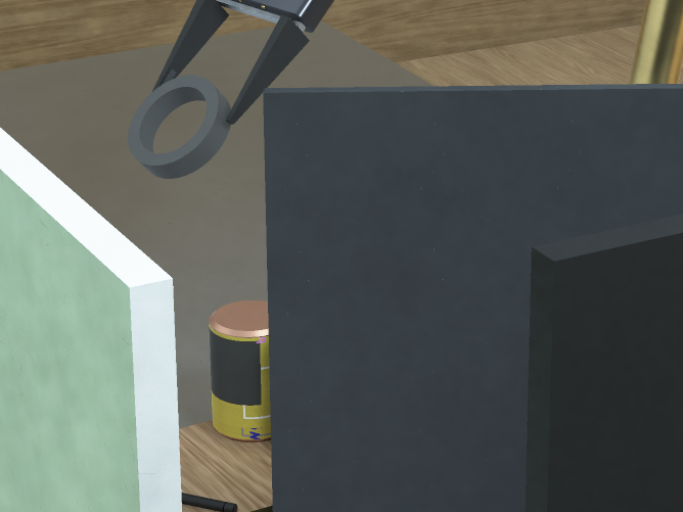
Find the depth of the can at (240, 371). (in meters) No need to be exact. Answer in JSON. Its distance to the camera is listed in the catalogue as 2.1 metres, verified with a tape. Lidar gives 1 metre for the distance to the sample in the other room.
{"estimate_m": 2.1}
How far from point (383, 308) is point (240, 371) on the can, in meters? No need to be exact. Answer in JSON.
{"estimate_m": 0.5}
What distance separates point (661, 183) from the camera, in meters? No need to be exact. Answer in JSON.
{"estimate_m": 1.6}
